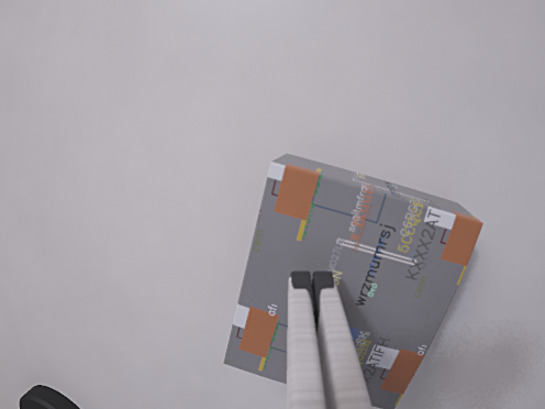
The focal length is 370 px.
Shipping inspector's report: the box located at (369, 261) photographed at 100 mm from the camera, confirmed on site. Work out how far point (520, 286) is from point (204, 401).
I get 152 mm.

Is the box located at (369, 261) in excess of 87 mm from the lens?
yes

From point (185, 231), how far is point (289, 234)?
It comes to 55 mm.

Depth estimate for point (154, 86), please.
The depth is 131 mm.

